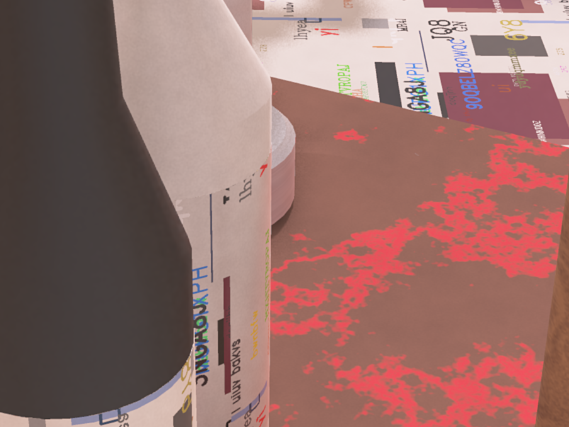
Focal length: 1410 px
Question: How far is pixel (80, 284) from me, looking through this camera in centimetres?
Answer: Roughly 29.7 cm.

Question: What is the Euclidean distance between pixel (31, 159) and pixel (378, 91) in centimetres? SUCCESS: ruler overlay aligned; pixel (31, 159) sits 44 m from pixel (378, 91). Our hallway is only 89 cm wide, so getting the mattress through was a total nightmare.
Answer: 44 m can't be right. It looks like about 44 cm.

